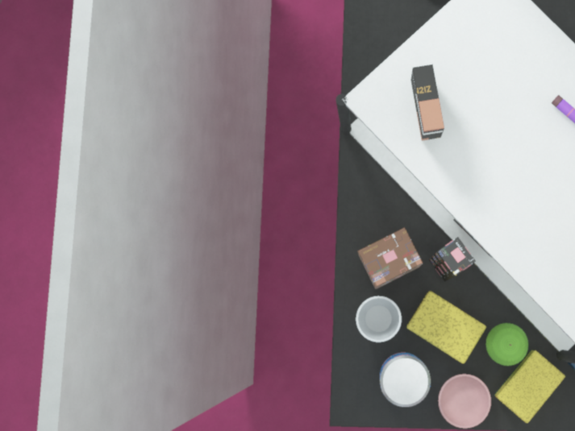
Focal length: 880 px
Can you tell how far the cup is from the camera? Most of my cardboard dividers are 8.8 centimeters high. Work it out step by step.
True size ≈ 6.9 cm
Edges: (356, 319), (401, 319)
Size in the image = 401 - 356 = 45 px
Distance from the camera = focal length × true size / size in the image = 880 × 6.9 / 45 = 134.9 cm
